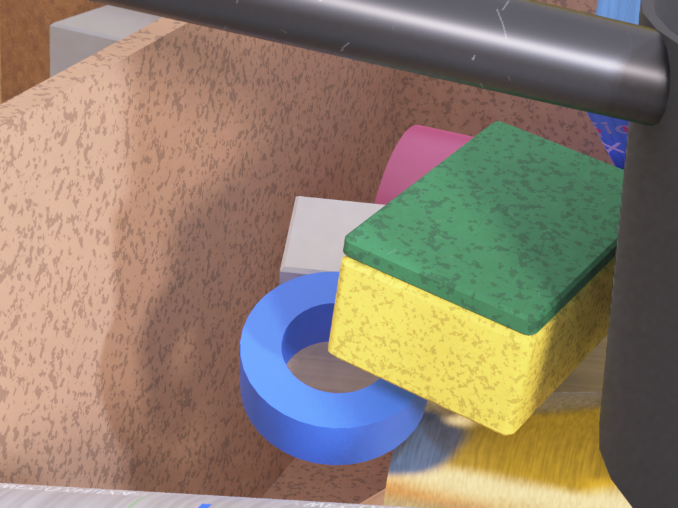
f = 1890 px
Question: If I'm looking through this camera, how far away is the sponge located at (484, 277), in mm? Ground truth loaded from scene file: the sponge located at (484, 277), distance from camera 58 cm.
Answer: 580 mm

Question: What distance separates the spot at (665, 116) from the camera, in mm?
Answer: 507 mm

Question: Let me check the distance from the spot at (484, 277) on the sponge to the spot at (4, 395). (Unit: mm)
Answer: 171 mm

